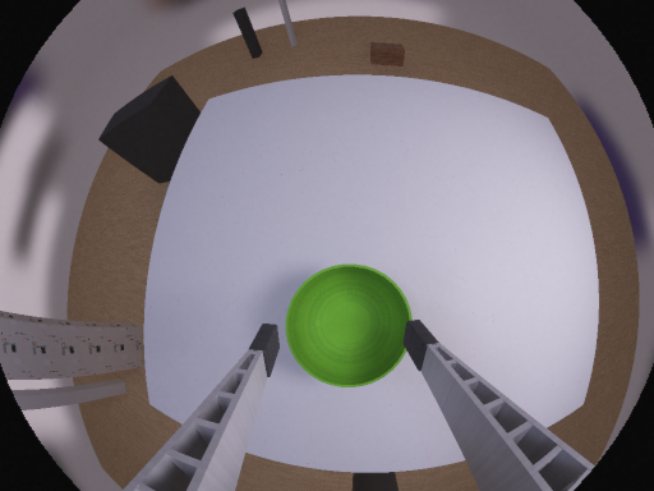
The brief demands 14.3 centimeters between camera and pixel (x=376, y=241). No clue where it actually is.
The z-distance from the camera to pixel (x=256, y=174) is 33.4 centimeters.
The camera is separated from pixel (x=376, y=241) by 28.2 centimeters.
